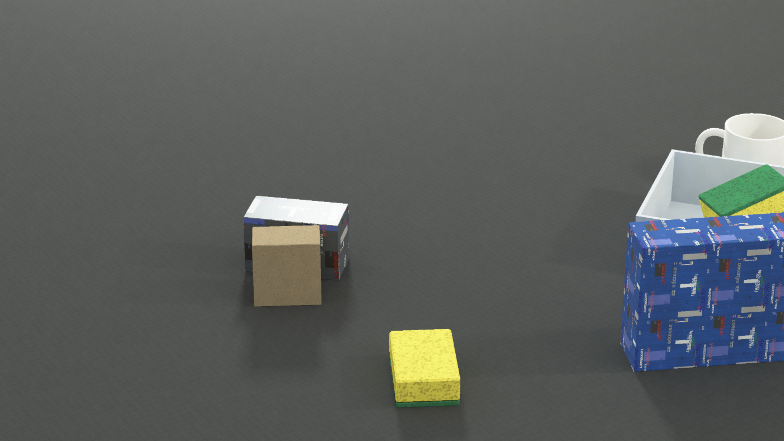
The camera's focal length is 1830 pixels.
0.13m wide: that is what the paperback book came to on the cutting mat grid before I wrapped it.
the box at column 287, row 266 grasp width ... 0.08m
